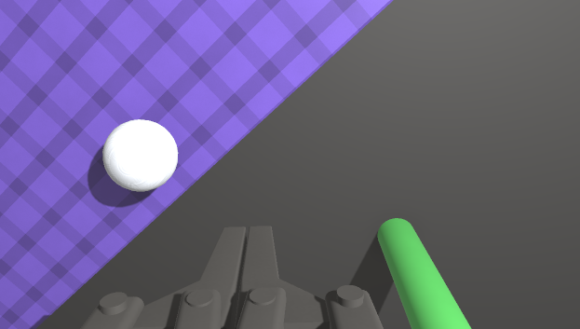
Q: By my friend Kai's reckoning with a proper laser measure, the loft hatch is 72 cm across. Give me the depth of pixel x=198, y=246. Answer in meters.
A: The depth is 1.094 metres.
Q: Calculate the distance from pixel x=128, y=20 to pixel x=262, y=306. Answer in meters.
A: ~0.319 metres
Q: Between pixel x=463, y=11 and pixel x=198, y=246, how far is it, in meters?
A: About 0.824 metres apart.
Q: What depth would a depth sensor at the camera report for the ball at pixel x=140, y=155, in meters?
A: The depth is 0.308 metres.
